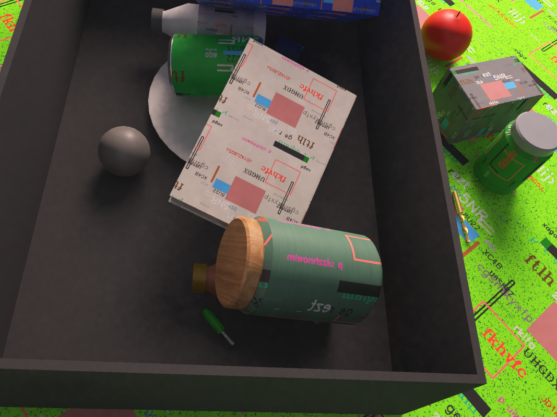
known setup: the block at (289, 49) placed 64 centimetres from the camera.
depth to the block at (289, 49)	64 centimetres
